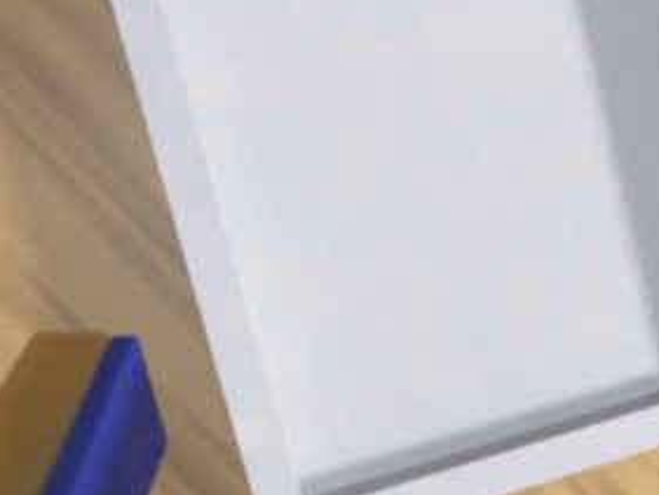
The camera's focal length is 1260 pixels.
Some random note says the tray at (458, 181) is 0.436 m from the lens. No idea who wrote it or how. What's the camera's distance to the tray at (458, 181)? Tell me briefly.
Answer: Close to 0.225 m.
